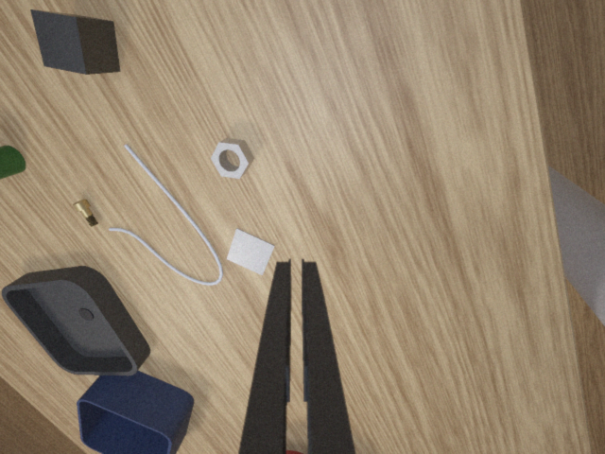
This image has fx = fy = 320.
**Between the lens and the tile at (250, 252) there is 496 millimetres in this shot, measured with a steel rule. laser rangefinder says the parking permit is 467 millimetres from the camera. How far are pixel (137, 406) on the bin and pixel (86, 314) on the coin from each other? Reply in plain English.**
219 millimetres

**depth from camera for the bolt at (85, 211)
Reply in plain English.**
Depth: 515 millimetres.

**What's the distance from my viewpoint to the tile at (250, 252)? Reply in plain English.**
496 millimetres.

